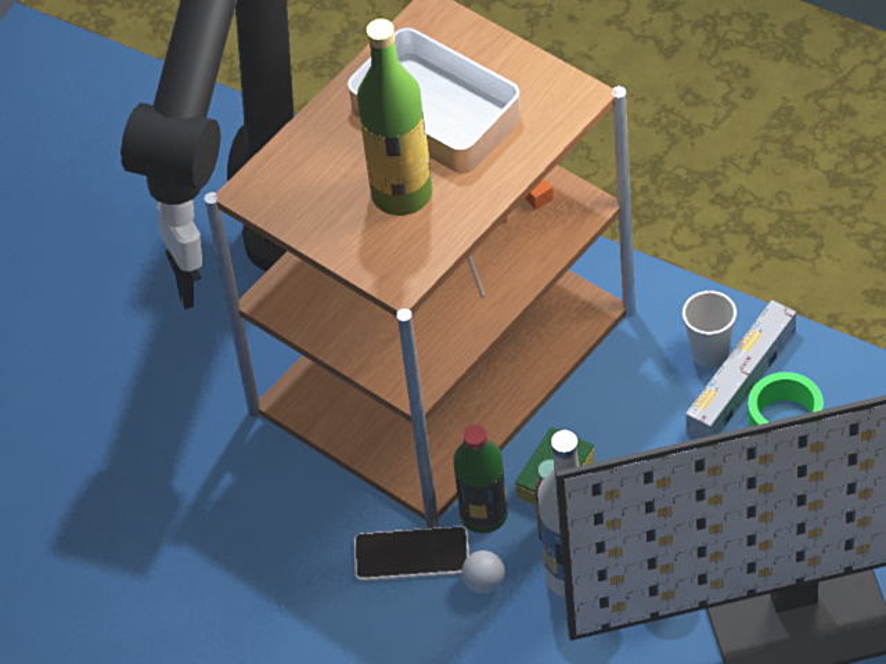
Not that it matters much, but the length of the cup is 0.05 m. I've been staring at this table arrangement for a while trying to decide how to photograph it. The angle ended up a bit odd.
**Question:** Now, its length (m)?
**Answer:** The longest visible dimension of the cup is 0.05 m.

